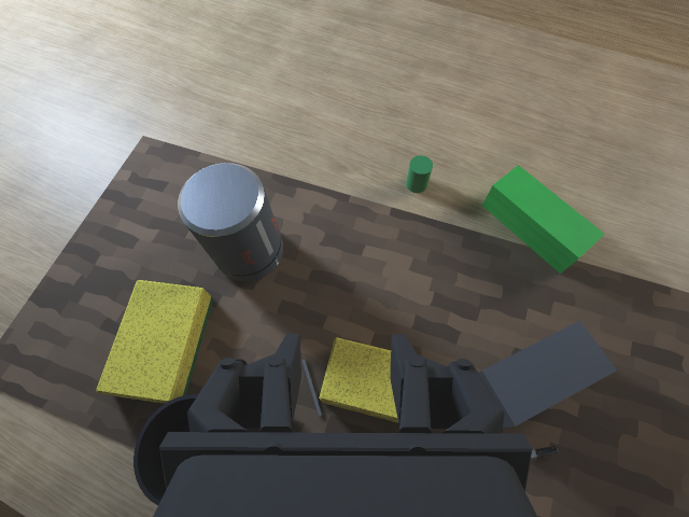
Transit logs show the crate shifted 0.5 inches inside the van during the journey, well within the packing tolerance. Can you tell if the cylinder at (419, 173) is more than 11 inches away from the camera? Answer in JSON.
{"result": true}
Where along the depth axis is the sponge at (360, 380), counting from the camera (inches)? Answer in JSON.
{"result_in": 13.9}
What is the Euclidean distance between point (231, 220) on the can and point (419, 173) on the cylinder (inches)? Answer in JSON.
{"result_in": 8.3}
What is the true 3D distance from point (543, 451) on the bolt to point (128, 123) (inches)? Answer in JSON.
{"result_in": 23.3}
